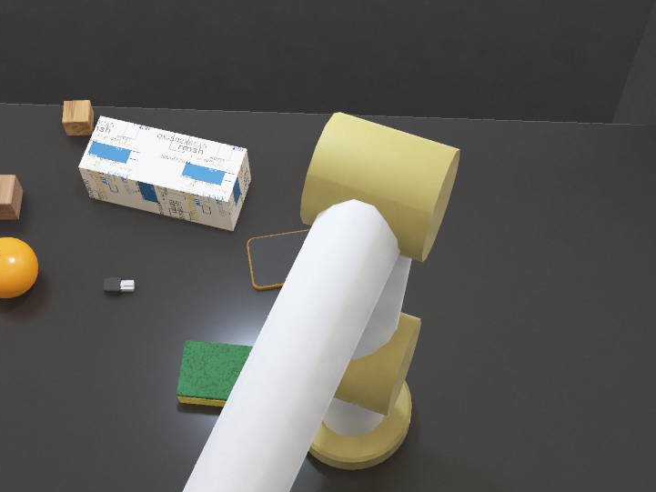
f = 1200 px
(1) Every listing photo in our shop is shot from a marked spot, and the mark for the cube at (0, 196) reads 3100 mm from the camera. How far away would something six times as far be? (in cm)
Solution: 1860 centimetres.
